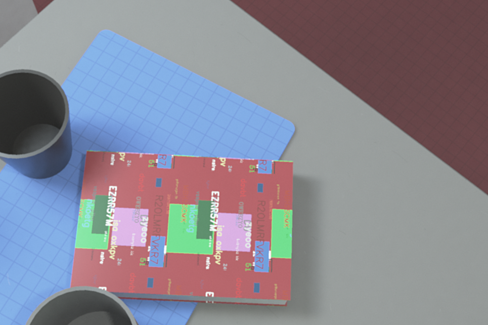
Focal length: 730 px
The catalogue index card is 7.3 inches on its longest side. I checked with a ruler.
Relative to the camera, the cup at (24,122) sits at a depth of 26.5 inches.
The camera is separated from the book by 24.8 inches.
